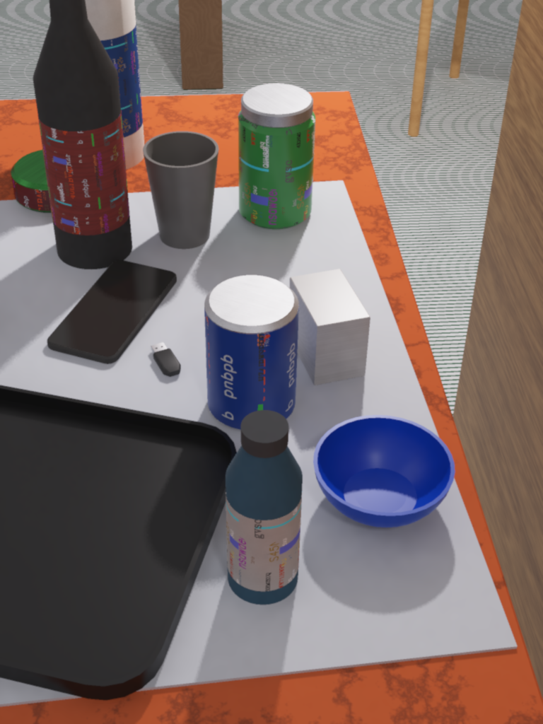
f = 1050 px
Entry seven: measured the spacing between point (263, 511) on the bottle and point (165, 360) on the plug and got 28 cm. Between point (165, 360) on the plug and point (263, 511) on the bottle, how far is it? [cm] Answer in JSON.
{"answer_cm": 28}
